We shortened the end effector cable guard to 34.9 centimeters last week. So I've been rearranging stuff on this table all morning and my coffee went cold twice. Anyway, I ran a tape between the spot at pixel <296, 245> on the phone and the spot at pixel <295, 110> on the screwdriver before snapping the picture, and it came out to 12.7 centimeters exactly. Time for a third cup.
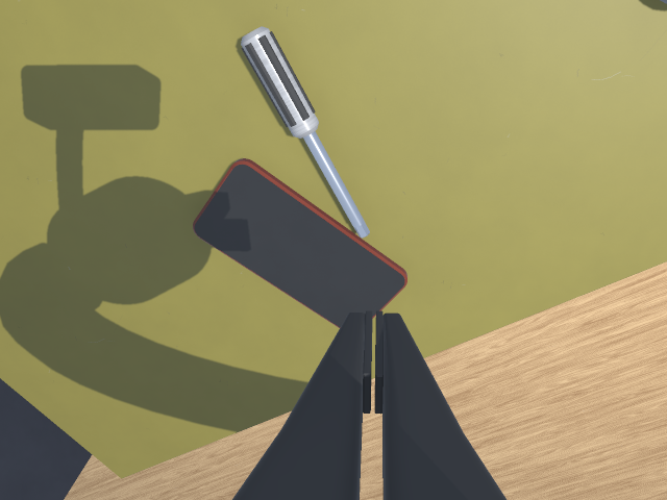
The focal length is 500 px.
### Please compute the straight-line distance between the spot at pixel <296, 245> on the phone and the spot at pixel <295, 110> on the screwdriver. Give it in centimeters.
12.7 centimeters

